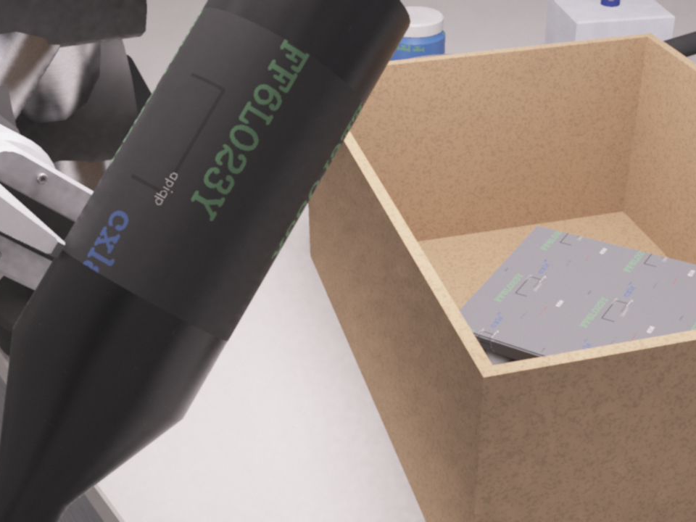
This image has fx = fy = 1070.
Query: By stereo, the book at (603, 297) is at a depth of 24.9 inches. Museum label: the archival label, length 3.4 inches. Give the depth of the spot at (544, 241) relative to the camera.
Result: 27.1 inches
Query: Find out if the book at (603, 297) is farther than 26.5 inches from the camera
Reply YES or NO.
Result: NO
